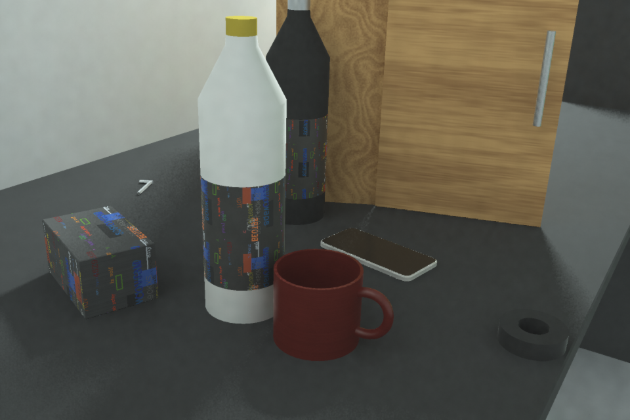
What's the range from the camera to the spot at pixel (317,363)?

roughly 64.8 cm

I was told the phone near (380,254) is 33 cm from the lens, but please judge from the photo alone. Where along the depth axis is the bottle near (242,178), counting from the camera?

roughly 65 cm

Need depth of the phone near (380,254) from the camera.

roughly 86 cm

